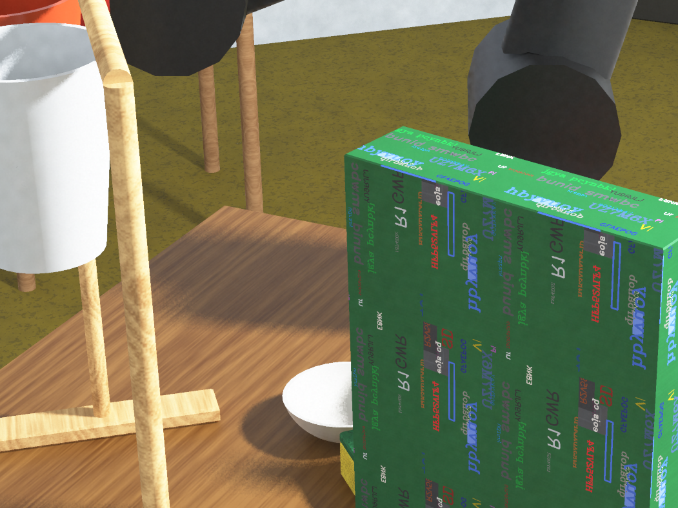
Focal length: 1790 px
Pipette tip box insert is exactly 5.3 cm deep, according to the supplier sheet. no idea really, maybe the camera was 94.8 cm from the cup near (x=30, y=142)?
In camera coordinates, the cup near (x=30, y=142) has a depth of 77.8 cm.
